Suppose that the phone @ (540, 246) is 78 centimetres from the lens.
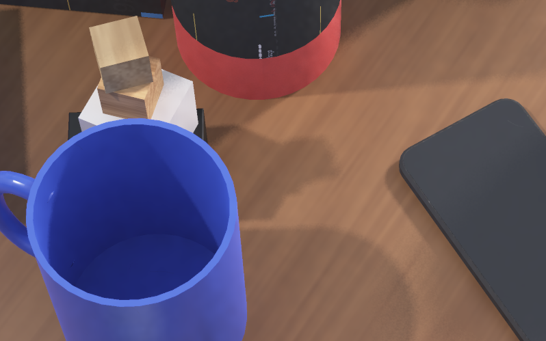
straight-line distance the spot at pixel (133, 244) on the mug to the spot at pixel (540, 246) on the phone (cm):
20
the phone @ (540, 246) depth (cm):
78
